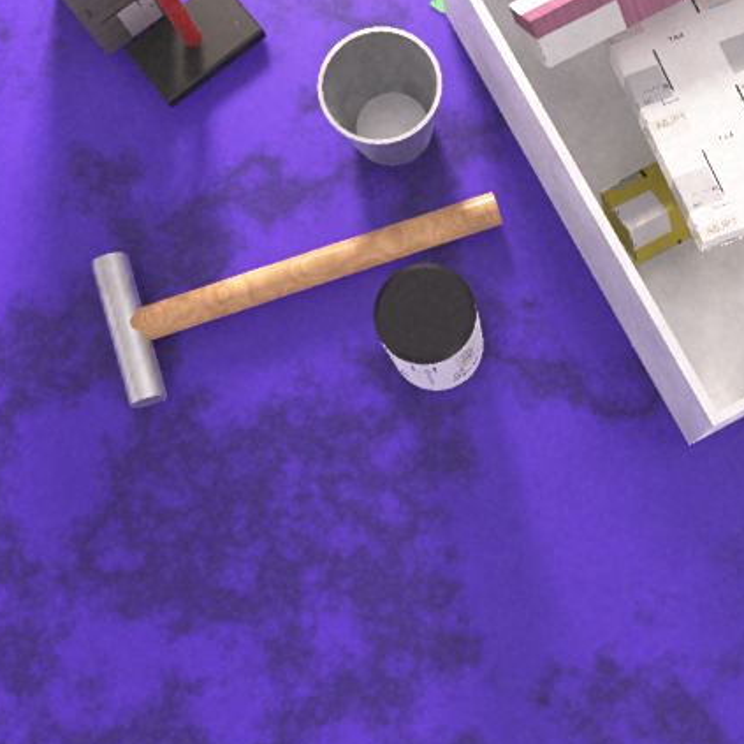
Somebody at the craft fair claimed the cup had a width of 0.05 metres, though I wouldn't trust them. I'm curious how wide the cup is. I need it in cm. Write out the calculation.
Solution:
Depth ≈ 87.5 cm
Edge pixels: (338, 43), (430, 135)
Size in the image = √((430 - 338)² + (135 - 43)²) = 130 px
Focal length ≈ 1260 px
Real size = depth · size in the image / focal length = 87.5 · 130 / 1260 = 9.0 cm
